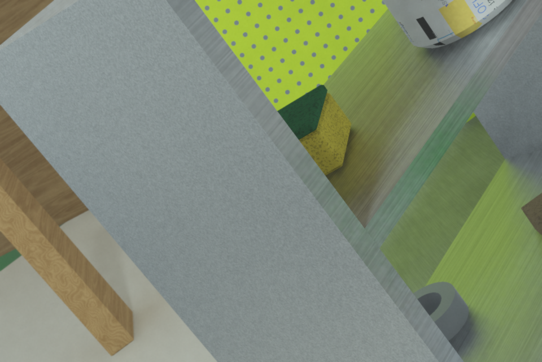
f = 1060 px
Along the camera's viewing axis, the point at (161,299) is 3.306 m out.
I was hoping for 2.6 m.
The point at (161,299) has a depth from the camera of 3.306 m.
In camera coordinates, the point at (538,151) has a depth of 0.907 m.
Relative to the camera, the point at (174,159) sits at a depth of 0.574 m.
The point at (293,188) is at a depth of 0.533 m.
